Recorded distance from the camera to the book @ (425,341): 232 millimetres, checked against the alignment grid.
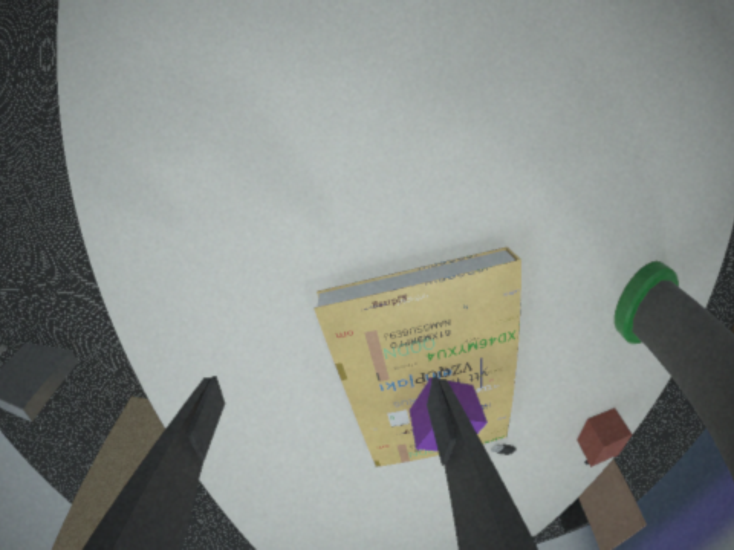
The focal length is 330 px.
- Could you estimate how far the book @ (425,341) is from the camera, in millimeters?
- 232 millimetres
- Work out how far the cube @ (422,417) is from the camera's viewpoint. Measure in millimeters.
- 237 millimetres
